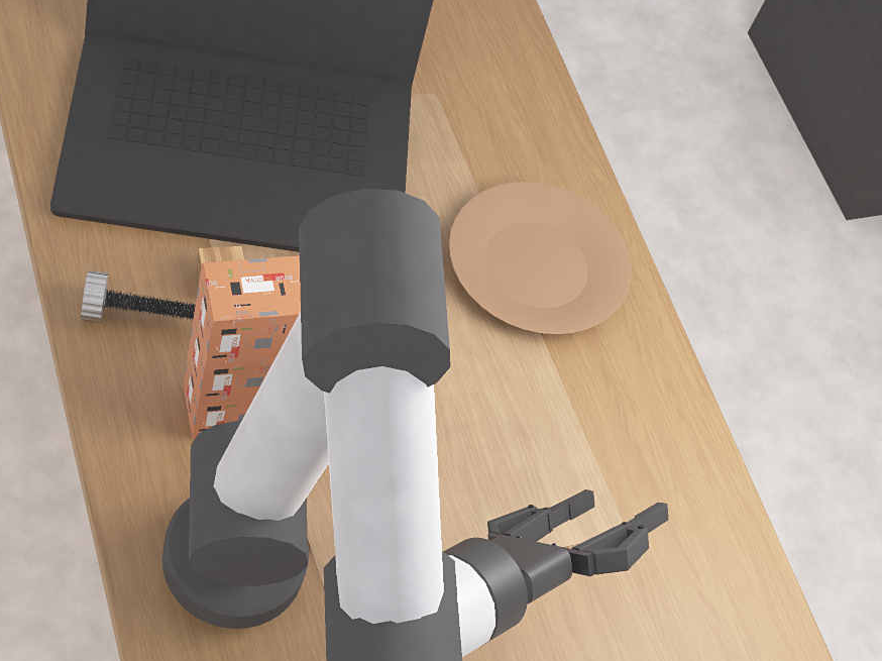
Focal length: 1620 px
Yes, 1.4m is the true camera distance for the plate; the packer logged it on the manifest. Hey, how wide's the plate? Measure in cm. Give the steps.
Depth ≈ 140.0 cm (your figure)
Endpoints: (453, 225), (626, 290)
Span in pixels = sqrt((626 - 453)^2 + (290 - 225)^2) = 185 px
True span = depth * span in pixels / focal length = 140.0 * 185 / 1620 = 16.0 cm
